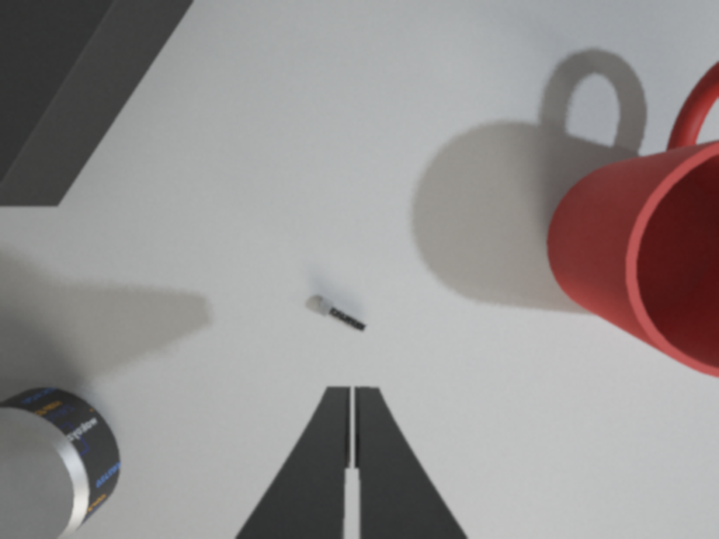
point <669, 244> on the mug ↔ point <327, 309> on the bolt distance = 6.6 in
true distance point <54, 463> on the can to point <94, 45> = 8.2 in
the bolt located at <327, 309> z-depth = 8.5 in
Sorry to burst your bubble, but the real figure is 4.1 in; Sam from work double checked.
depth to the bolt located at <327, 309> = 4.1 in
